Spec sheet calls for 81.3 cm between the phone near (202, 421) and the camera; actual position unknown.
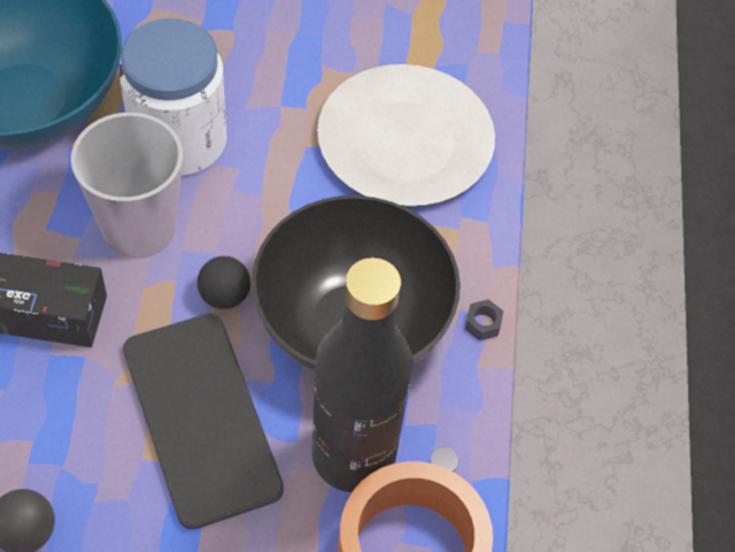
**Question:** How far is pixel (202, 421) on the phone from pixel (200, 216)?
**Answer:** My estimate is 18 cm.

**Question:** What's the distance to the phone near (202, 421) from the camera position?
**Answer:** The camera is 91.7 cm from the phone near (202, 421).

